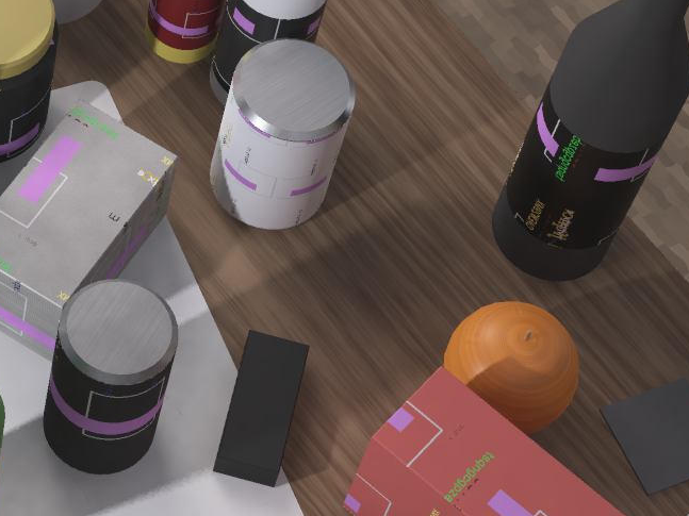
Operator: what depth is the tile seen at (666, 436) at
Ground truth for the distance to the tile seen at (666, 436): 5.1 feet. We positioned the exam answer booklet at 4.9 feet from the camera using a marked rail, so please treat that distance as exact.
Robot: 5.1 feet.
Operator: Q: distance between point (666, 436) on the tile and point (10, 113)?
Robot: ~1.5 feet.
